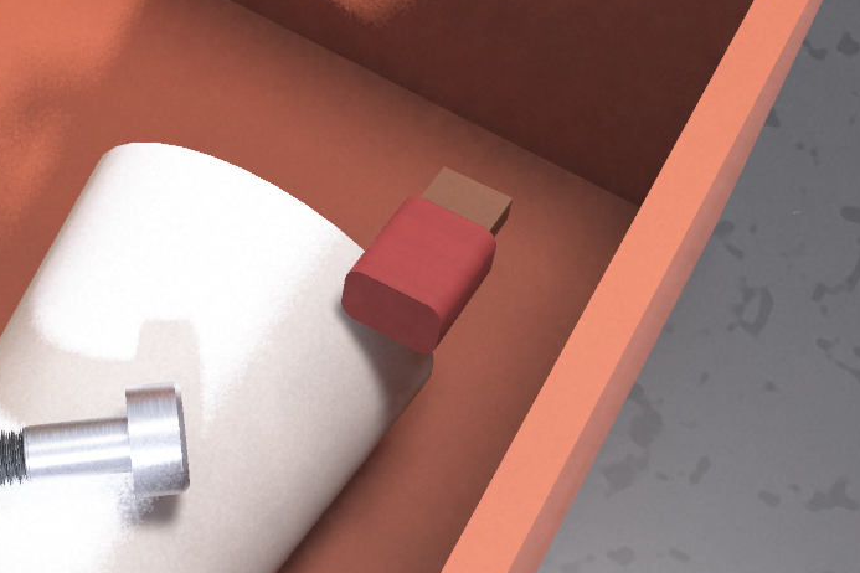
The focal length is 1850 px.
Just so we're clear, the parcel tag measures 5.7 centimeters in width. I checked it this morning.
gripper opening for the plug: 2 centimeters
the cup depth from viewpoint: 33.4 centimeters
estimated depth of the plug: 33.7 centimeters
